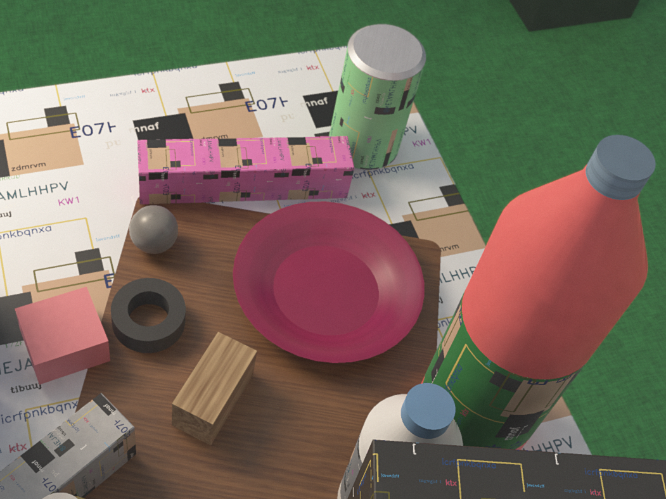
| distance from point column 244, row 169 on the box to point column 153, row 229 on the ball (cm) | 9.5 |
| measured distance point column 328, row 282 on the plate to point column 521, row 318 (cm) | 26.7 |
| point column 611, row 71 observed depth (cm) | 227.3 |
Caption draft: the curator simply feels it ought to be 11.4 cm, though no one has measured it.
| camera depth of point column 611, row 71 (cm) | 227.3 |
